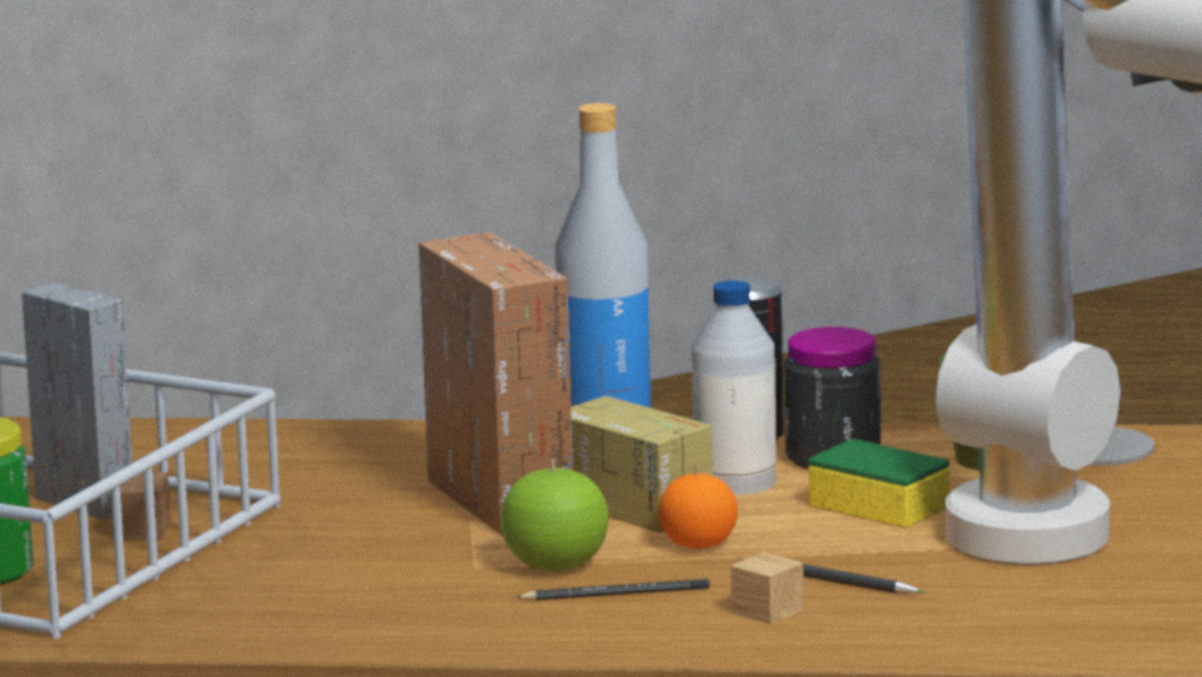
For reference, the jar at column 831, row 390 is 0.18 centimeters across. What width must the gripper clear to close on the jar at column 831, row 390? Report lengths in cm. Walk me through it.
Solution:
0.18 centimeters can't be right, so I'll go by the picture.
Depth ~ 367.9 cm
Opposite edges: (785, 398), (880, 398)
Span in pixels = 880 - 785 = 95 px
Focal length ~ 4480 px
True span = depth * span in pixels / focal length = 367.9 * 95 / 4480 = 7.8 cm
